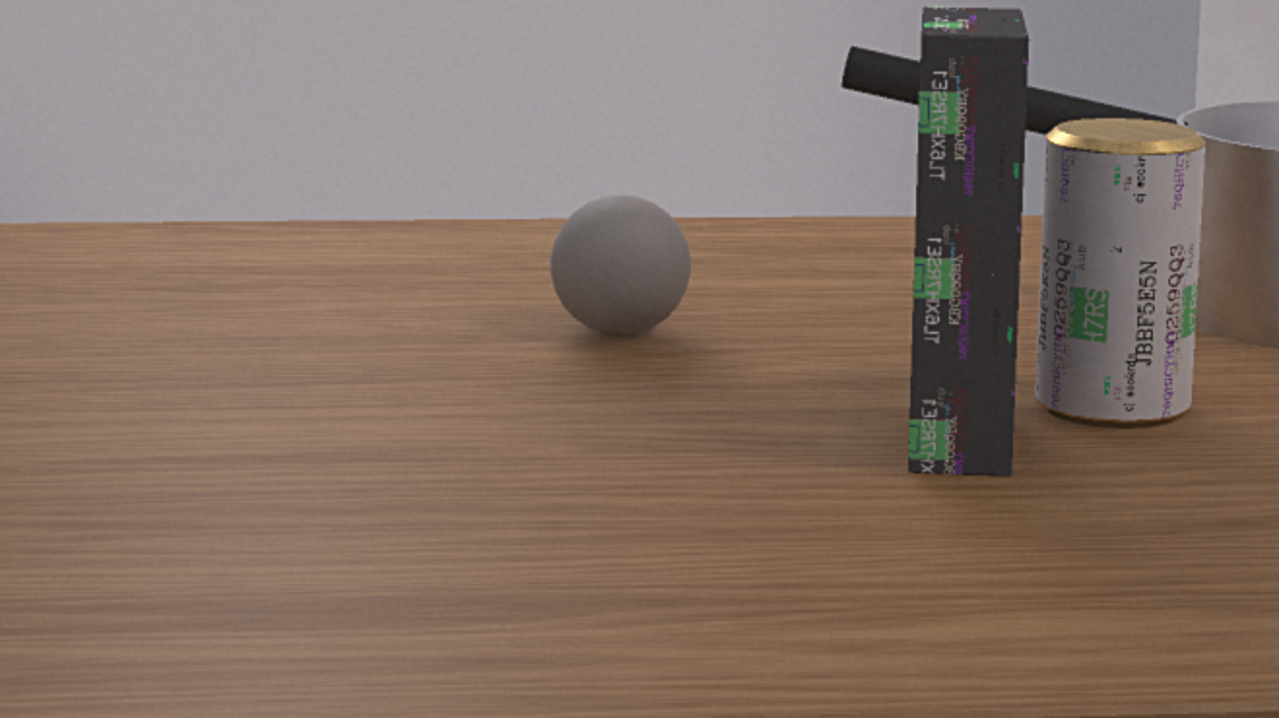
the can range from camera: 105.8cm
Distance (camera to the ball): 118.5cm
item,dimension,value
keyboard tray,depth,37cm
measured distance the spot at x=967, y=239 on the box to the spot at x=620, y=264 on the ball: 24.1cm
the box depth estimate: 98.9cm
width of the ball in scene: 6.4cm
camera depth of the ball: 118.5cm
